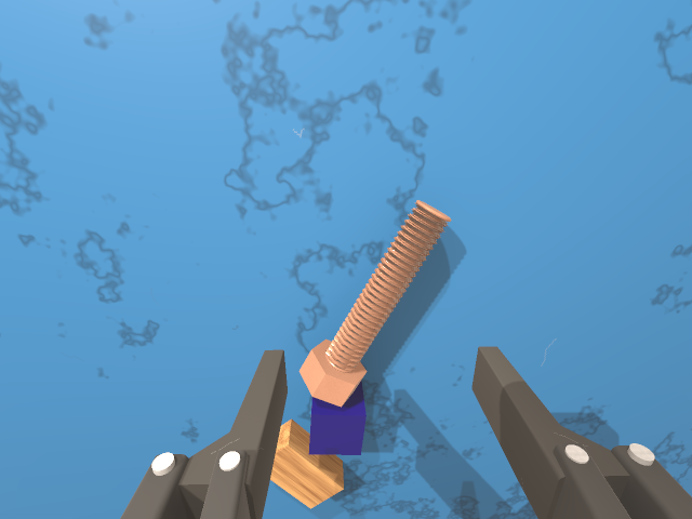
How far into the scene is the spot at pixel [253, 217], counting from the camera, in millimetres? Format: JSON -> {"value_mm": 177}
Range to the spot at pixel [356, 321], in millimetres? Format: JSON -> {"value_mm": 180}
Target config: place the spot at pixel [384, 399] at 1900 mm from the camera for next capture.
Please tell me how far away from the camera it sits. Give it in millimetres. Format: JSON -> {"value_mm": 228}
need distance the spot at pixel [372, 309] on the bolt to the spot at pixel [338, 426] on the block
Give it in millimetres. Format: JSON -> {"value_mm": 74}
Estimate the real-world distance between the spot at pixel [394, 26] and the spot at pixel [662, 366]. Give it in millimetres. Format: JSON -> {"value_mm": 272}
